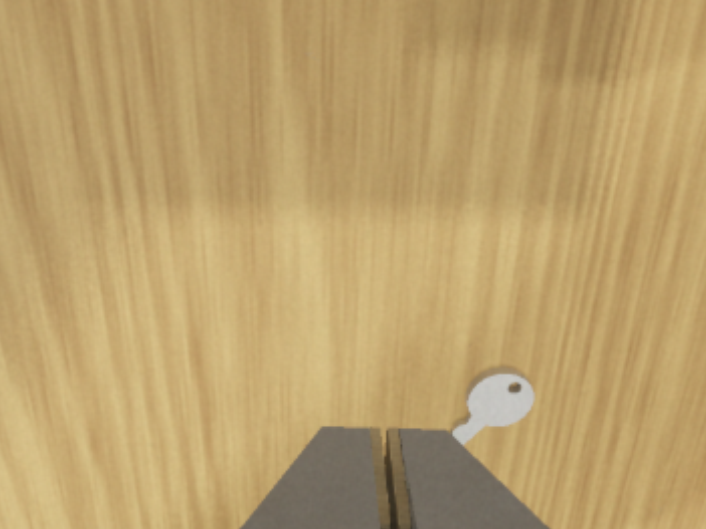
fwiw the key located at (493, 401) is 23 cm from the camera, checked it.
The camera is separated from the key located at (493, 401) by 23 cm.
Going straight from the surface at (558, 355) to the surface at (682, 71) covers 9.3 cm.
